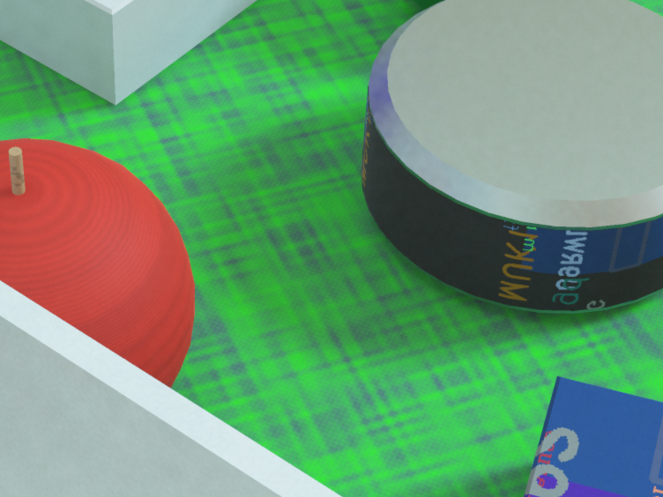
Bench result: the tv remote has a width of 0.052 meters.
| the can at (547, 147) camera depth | 0.419 meters. |
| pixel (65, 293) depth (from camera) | 0.352 meters. |
